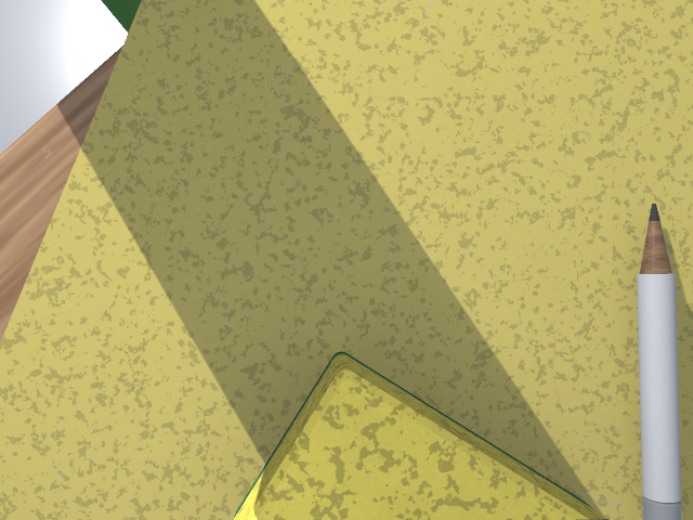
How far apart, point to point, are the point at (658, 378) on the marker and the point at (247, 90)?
15.5 centimeters
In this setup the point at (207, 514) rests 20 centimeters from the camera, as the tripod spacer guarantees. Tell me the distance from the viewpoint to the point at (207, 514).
20 centimeters
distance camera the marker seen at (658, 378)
19.6 centimeters
